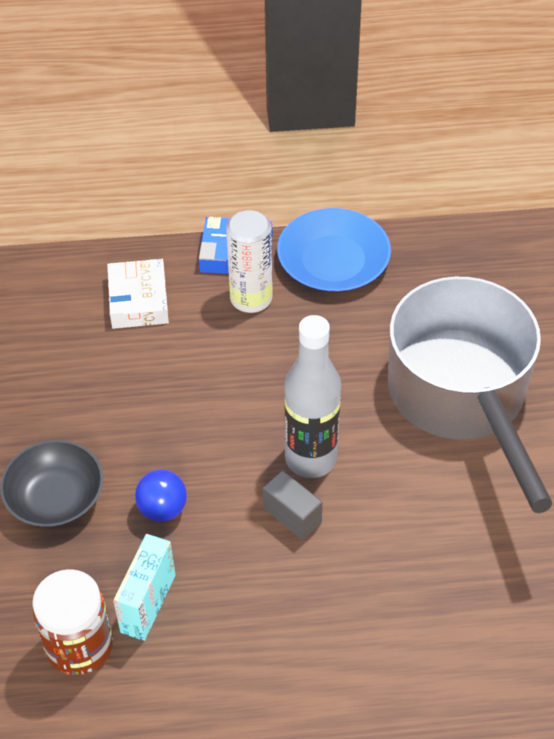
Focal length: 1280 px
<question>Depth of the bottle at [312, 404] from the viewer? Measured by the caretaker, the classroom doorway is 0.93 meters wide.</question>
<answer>1.35 meters</answer>
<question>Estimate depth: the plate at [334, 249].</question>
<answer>1.67 meters</answer>
